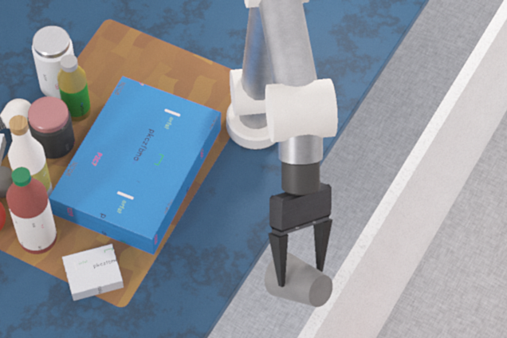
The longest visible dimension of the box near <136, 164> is 0.3 meters.
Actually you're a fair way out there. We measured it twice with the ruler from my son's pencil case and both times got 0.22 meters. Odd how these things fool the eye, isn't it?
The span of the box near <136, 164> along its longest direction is 0.22 meters.
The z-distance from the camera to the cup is 1.22 meters.
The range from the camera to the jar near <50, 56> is 1.5 meters.
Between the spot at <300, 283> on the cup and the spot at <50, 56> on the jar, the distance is 0.5 meters.
